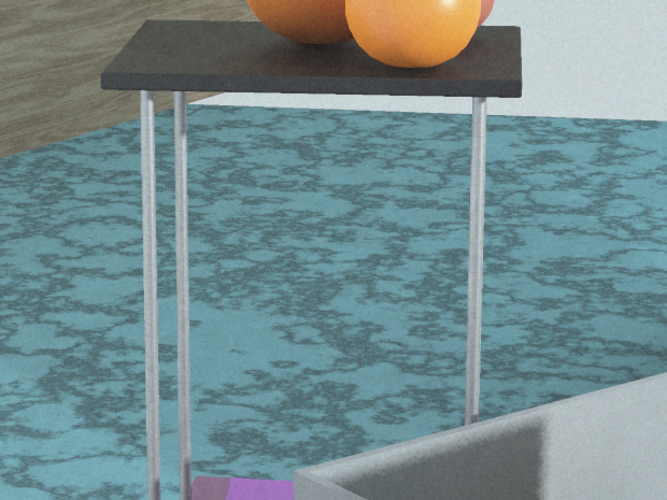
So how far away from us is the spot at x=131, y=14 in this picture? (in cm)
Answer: Maybe 546.7 cm.
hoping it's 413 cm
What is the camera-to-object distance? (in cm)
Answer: Close to 546.7 cm.
